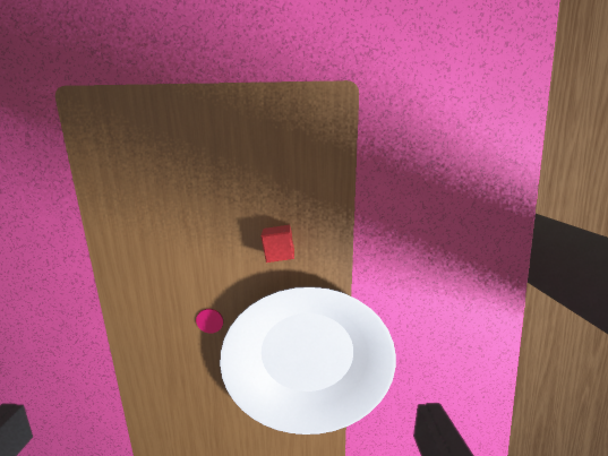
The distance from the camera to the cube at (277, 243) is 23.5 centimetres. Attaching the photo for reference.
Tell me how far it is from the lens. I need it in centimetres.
23.5 centimetres
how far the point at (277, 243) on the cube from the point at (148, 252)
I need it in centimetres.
10.6 centimetres
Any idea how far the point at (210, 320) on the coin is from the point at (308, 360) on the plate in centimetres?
9.1 centimetres
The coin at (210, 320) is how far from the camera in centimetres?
27.2 centimetres
